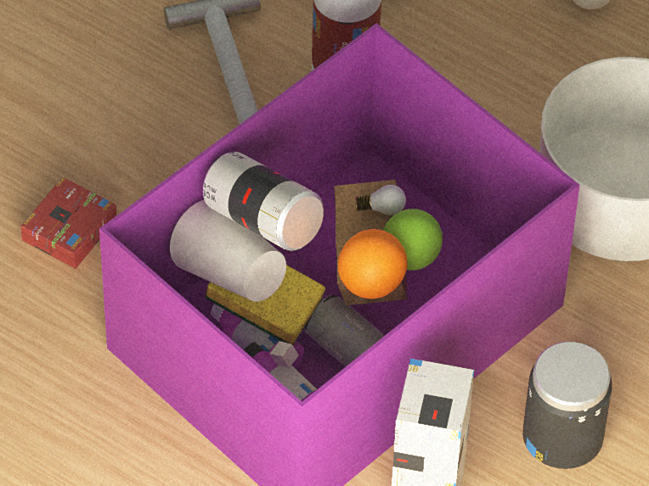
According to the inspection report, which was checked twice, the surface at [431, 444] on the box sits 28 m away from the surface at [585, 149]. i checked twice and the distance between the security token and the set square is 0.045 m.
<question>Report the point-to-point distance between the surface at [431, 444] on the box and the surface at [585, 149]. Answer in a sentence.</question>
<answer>I think there's been a mix-up: it looks like 0.55 m, not 28 m.</answer>
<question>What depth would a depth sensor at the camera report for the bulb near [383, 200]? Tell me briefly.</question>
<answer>3.42 m, roughly.</answer>
